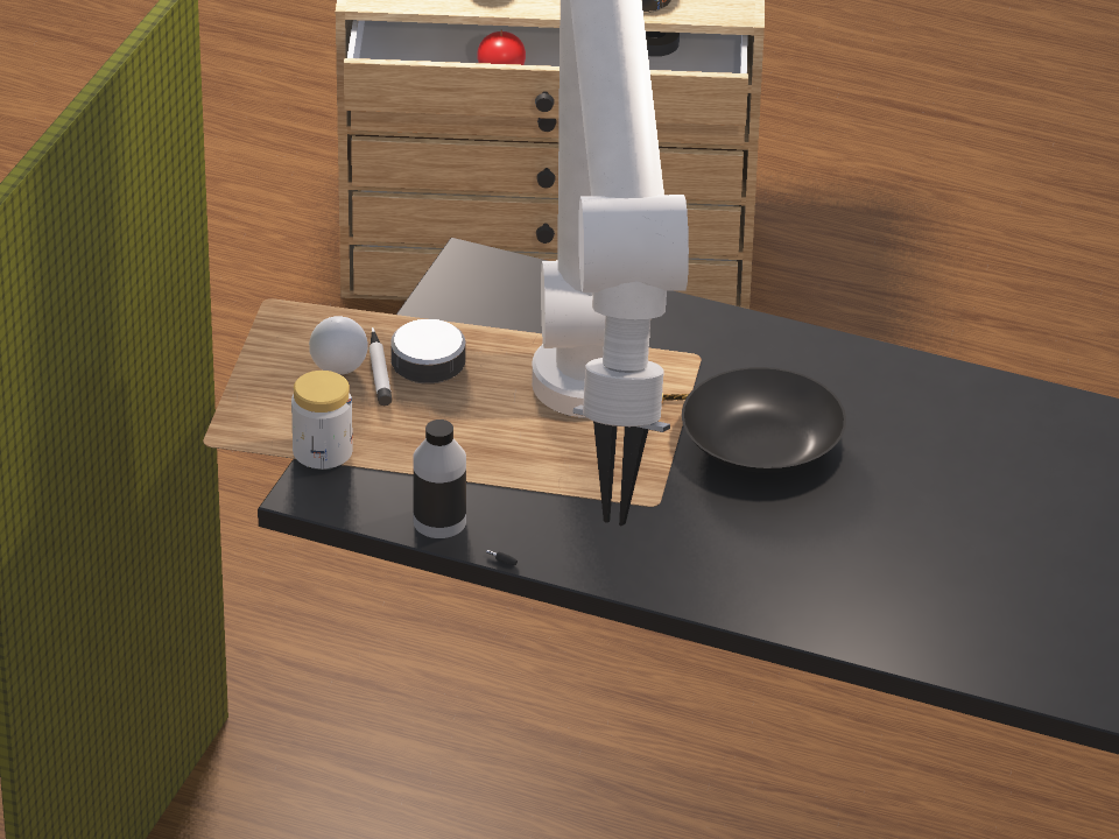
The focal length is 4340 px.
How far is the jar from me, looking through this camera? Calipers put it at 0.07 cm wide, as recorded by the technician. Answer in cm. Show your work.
0.07 cm can't be right, so I'll go by the picture.
Actual size ≈ 6.5 cm
Opposite edges: (291, 420), (351, 419)
Size in the image = √((351 − 291)² + (420 − 419)²) = 60 px
Distance = focal length × actual size / size in the image = 4340 × 6.5 / 60 = 470.2 cm
